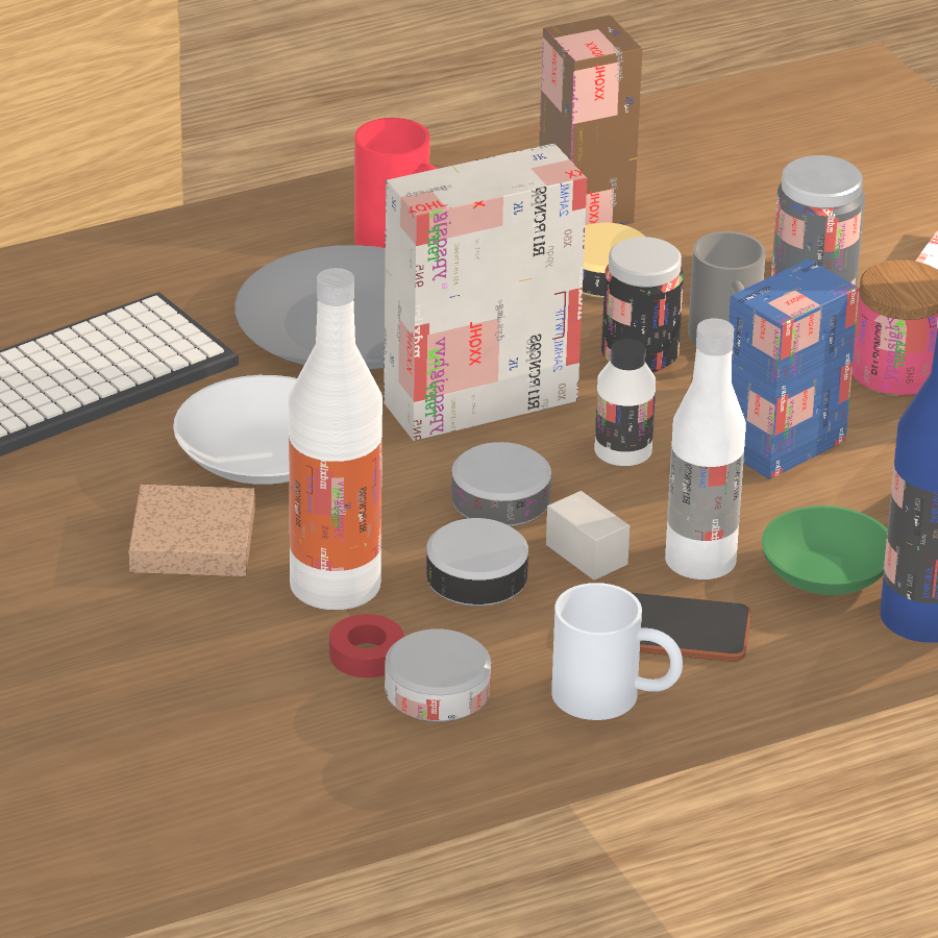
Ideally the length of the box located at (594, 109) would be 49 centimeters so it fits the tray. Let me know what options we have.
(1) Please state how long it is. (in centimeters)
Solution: 20 centimeters.
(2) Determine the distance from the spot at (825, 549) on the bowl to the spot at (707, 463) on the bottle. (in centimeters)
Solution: 16 centimeters.
